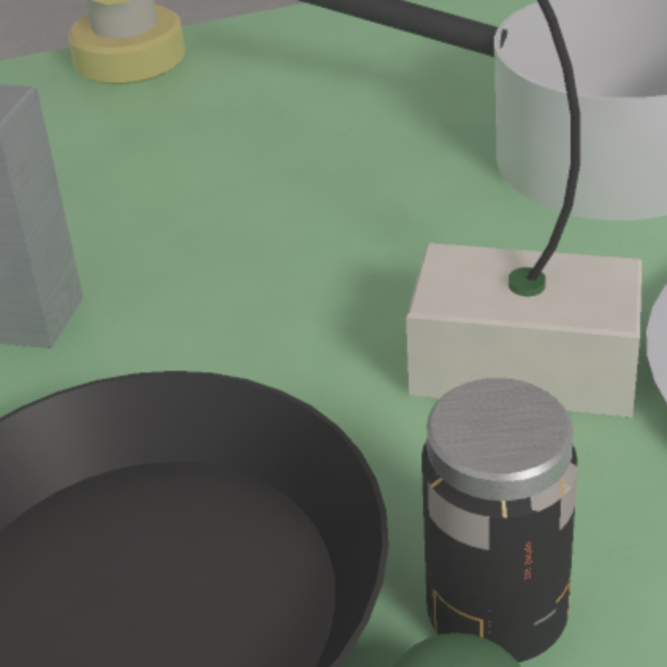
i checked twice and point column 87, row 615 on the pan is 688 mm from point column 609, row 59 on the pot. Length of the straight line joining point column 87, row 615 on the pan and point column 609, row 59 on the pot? 688 mm
